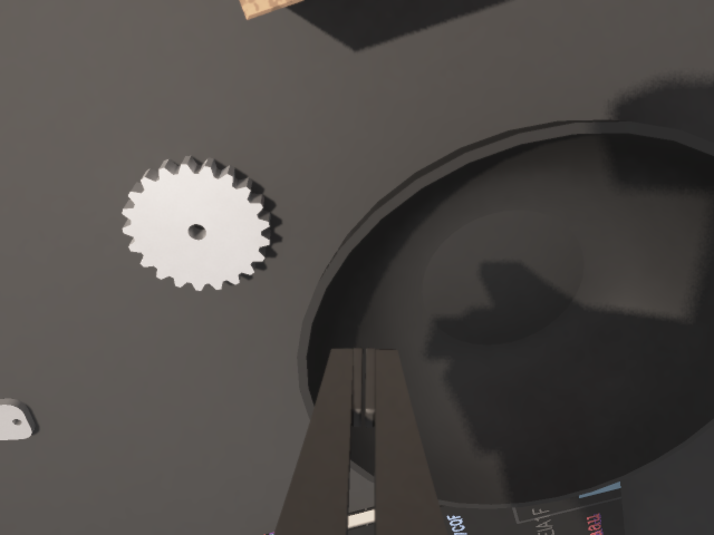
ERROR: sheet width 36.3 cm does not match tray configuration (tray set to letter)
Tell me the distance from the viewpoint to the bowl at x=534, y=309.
Around 23.2 cm.

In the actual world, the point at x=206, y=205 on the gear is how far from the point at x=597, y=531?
Around 28.7 cm.

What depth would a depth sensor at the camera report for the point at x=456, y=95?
Around 18.5 cm.

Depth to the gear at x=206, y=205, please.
Around 19.2 cm.

